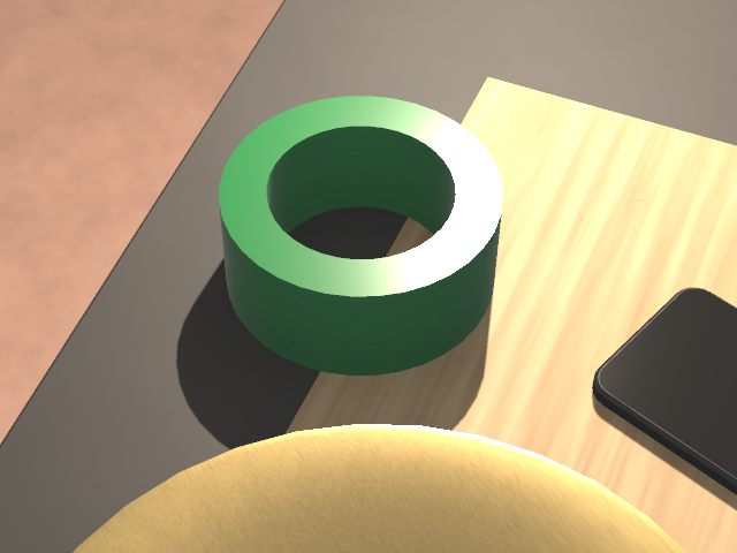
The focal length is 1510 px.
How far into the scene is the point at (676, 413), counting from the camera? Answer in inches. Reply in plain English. It's roughly 23 in from the lens.
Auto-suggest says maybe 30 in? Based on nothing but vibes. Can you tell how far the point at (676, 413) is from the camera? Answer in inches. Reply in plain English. Estimated at 23 in.
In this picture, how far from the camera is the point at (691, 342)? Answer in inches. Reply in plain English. Maybe 23.9 in.
